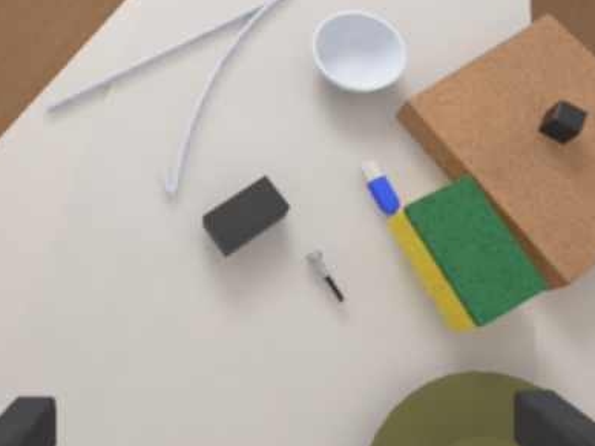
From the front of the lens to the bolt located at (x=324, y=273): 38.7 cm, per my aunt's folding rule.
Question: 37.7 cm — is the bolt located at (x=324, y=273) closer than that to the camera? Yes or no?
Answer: no

